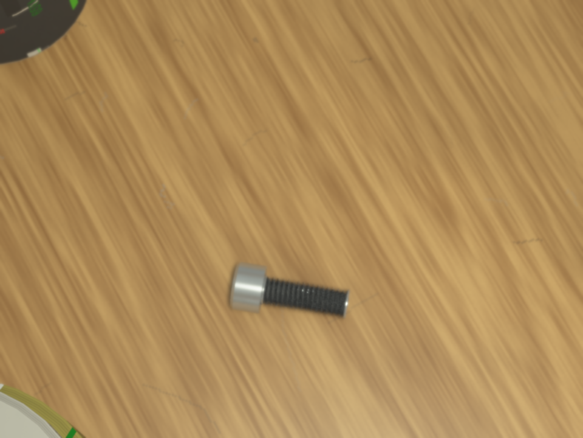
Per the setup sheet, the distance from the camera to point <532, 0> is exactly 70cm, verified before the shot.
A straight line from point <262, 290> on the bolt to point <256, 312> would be 1cm long.
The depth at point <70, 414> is 65.7cm.
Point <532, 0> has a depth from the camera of 70cm.
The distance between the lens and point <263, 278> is 65.3cm.
